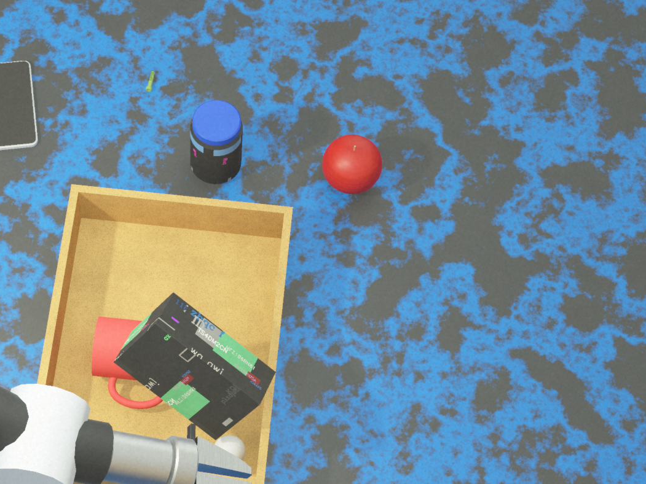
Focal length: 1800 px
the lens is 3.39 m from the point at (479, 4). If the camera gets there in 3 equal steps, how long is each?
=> 1.13 m
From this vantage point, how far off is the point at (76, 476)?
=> approximately 2.37 m
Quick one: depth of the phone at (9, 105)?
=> approximately 3.21 m
